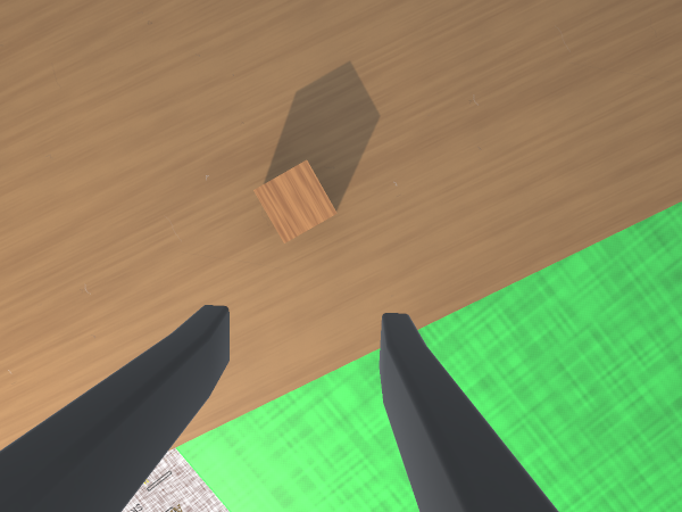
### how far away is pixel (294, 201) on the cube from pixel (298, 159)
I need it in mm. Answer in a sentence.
Going straight from pixel (294, 201) on the cube to pixel (298, 159) covers 43 mm.

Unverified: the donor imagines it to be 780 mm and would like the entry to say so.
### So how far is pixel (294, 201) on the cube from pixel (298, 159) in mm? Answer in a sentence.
As the crow flies, pixel (294, 201) on the cube to pixel (298, 159) is 43 mm.

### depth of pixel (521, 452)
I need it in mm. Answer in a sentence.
In camera coordinates, pixel (521, 452) has a depth of 349 mm.

